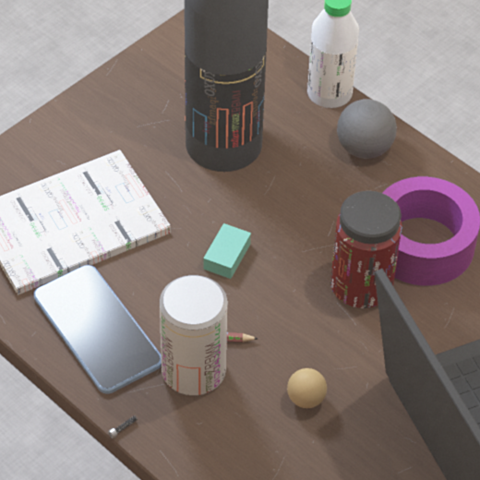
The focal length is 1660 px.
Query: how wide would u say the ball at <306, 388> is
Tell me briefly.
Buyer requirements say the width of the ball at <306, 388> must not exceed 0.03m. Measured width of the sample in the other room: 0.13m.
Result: Looks like 0.04m.
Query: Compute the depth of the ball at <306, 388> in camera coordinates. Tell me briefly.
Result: I'd say 1.65m.
